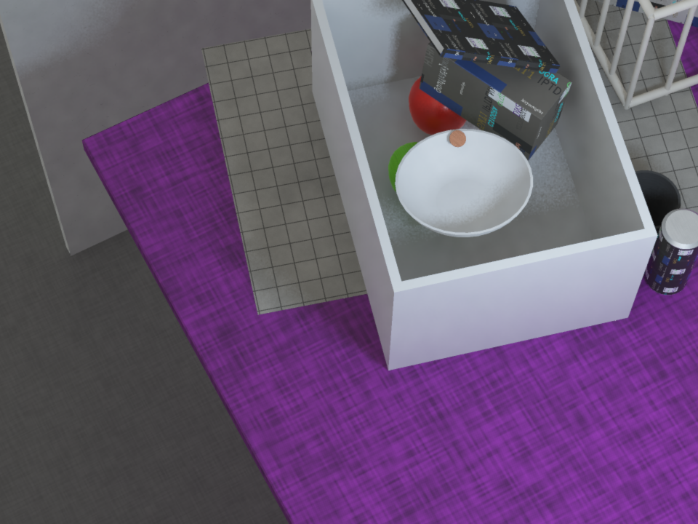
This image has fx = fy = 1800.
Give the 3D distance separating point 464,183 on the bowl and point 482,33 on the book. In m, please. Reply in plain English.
Measured in 3D, the distance from point 464,183 on the bowl to point 482,33 on the book is 0.18 m.
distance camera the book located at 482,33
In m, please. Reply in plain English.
The book located at 482,33 is at a depth of 2.09 m.
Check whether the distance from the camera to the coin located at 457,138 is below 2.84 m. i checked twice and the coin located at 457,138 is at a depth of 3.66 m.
no
